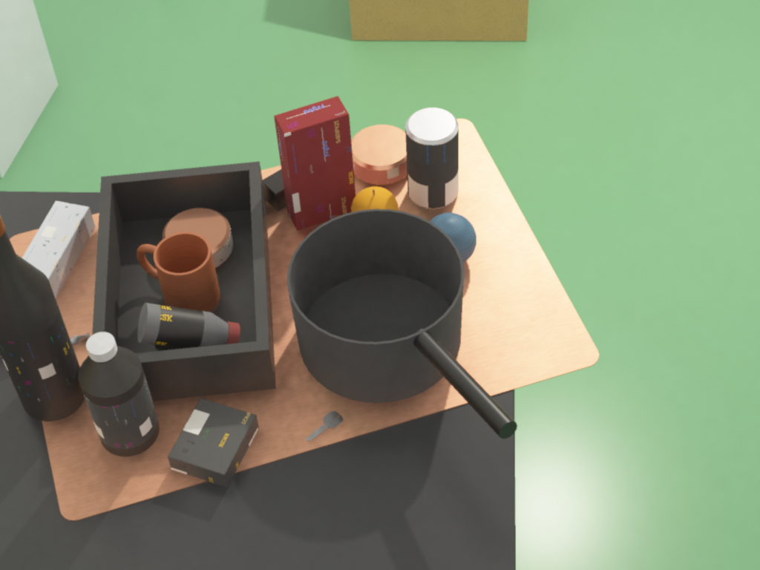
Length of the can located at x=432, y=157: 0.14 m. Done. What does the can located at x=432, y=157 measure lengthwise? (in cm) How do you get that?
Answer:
Real size = 14.0 cm (from the question)
So the length is 14.0 cm.
